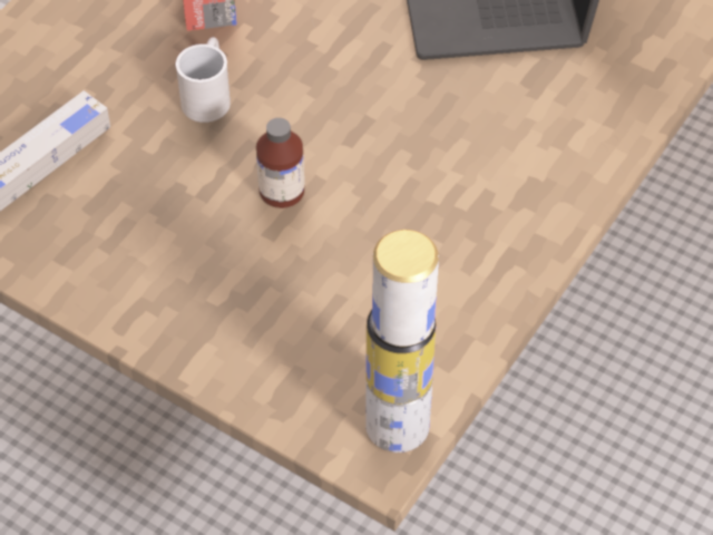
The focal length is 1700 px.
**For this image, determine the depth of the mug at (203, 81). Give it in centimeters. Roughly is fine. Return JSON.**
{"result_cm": 219}

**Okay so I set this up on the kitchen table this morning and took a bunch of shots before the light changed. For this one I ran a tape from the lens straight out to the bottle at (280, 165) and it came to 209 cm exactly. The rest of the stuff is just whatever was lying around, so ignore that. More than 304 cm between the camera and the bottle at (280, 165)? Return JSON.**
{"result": false}

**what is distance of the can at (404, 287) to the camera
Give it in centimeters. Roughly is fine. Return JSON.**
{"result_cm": 168}

